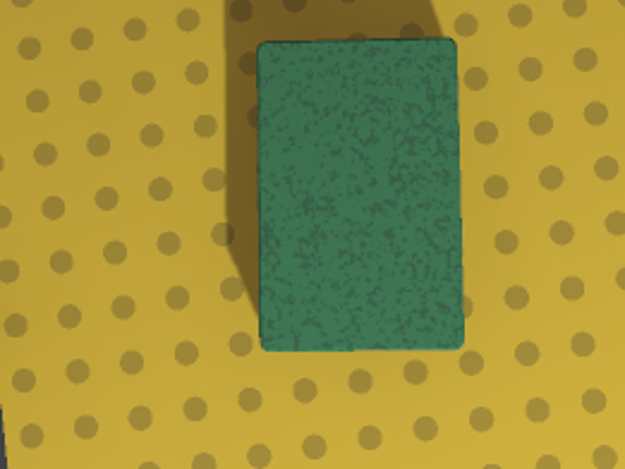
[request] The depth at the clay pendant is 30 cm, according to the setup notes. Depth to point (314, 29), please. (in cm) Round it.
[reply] 39
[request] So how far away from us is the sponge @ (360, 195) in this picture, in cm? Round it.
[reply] 36
